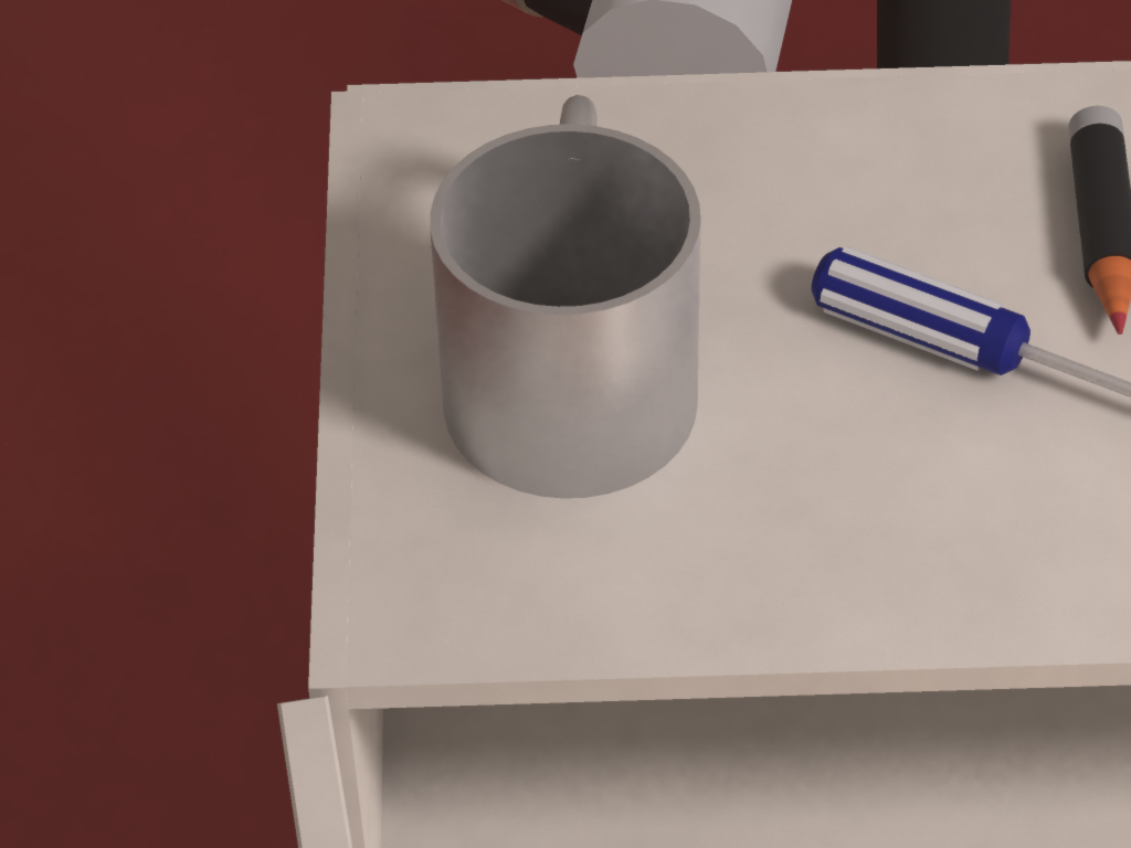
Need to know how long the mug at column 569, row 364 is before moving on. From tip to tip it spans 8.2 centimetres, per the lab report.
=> 8.2 centimetres
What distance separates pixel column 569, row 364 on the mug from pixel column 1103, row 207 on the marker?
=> About 14.9 centimetres
